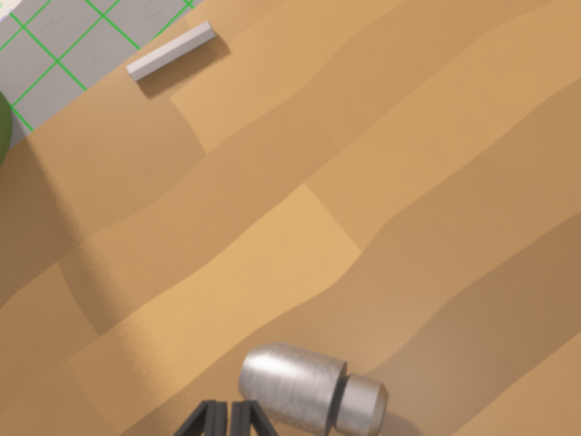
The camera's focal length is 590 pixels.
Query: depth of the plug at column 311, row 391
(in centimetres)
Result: 16.4 centimetres
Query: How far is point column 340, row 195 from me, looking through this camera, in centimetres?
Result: 20.1 centimetres
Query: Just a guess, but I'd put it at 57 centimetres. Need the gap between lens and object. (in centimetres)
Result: 20.1 centimetres
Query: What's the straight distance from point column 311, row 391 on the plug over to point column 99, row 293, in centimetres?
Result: 9 centimetres
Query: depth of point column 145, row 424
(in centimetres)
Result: 19.3 centimetres
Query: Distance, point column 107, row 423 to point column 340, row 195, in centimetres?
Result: 11 centimetres
